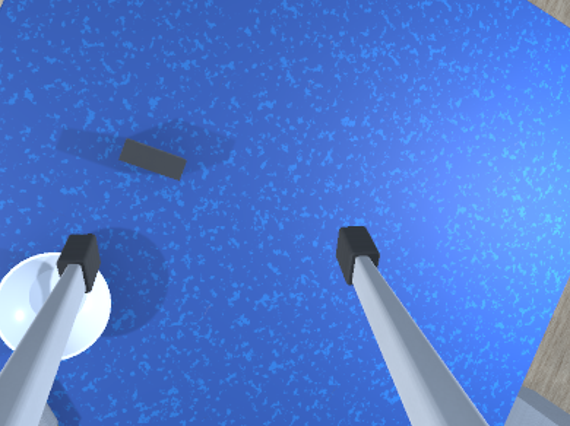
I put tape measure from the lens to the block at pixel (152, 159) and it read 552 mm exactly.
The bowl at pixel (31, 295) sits 566 mm from the camera.
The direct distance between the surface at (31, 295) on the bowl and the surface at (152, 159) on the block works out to 254 mm.
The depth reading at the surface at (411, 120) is 721 mm.
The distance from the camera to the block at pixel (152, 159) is 552 mm.
